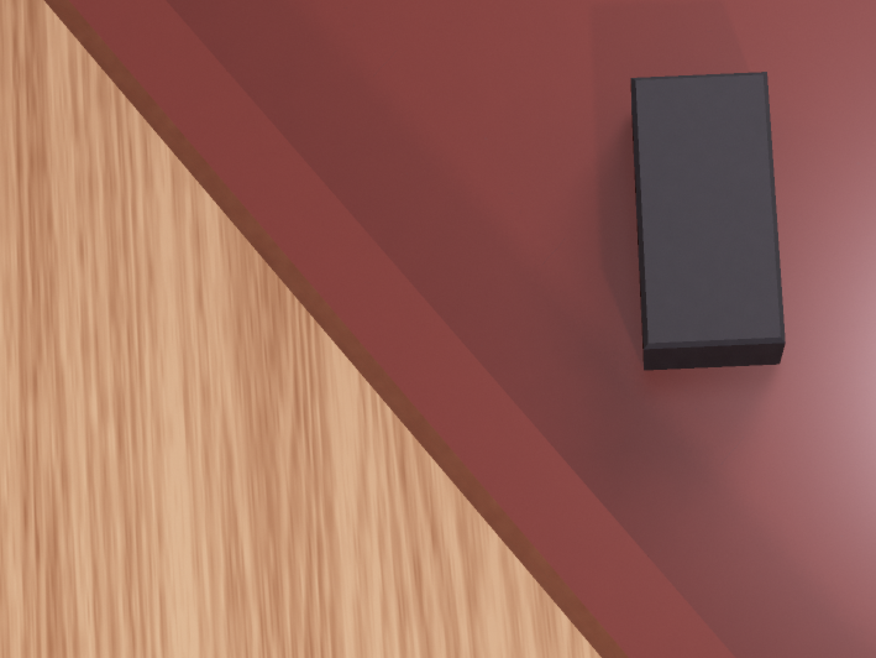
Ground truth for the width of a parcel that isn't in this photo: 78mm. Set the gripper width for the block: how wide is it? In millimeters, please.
27mm.
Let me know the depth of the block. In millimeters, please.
402mm.
